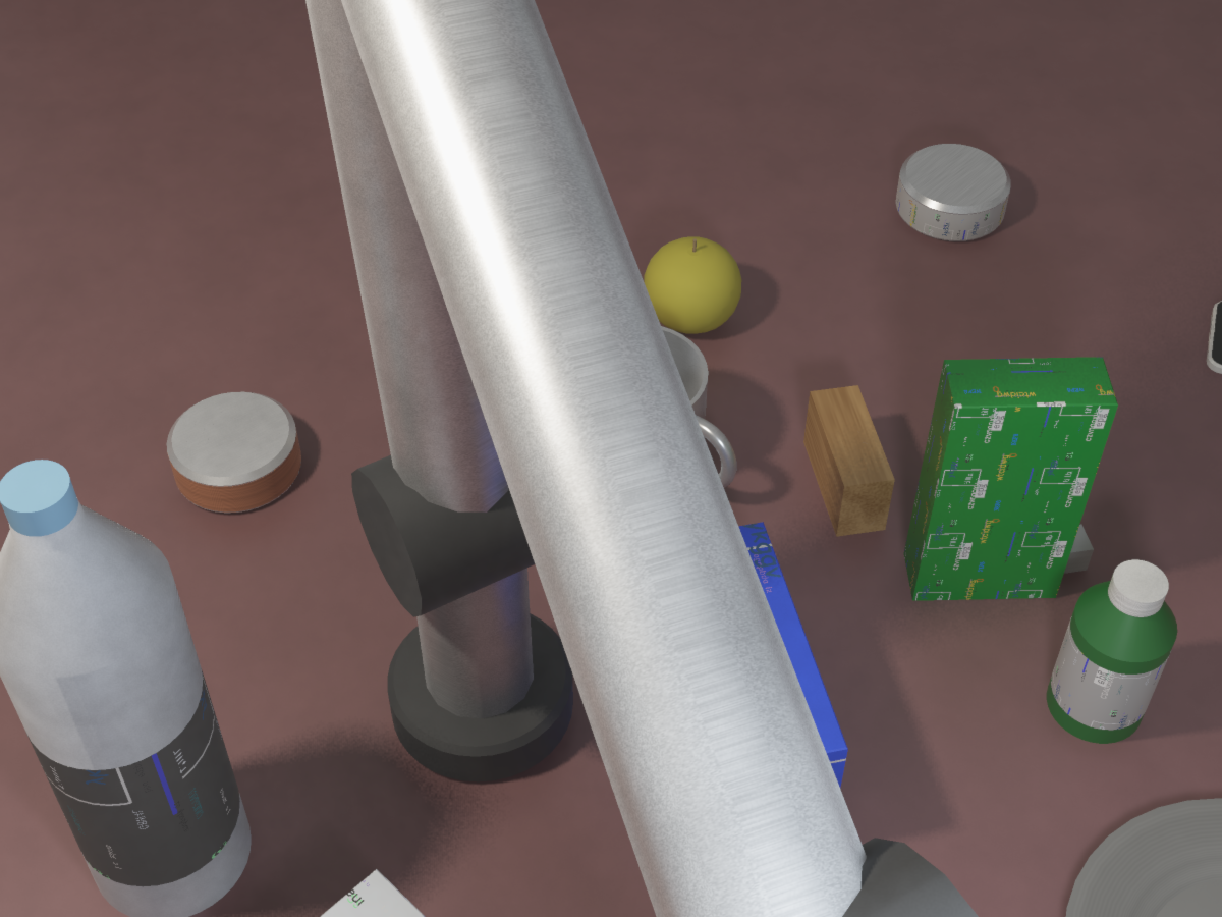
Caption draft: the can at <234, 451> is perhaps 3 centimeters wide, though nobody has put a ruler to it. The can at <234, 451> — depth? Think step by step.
Actual span ~ 8.3 cm
Opposite edges: (172, 470), (296, 434)
Apparent span = sqrt((296 - 172)**2 + (470 - 434)**2) = 129 px
Focal length ~ 1690 px
Depth = focal length * actual span / apparent span = 1690 * 8.3 / 129 = 108.7 cm
